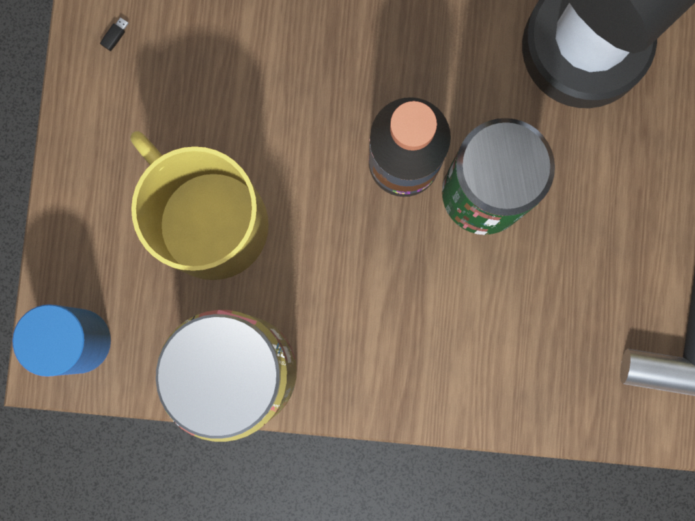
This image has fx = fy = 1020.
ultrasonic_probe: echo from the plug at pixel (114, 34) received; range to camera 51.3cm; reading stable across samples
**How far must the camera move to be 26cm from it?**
25.3cm

